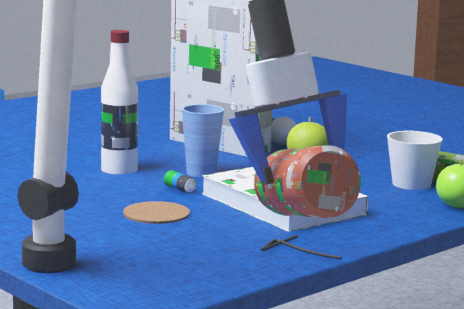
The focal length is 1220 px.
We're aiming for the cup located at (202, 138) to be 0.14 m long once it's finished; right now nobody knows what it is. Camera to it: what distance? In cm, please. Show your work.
Physical size ≈ 12.3 cm
Endpoints: (202, 104), (202, 176)
Size in the image = 176 − 104 = 72 px
Distance from the camera = focal length × physical size / size in the image = 1220 × 12.3 / 72 = 208.4 cm
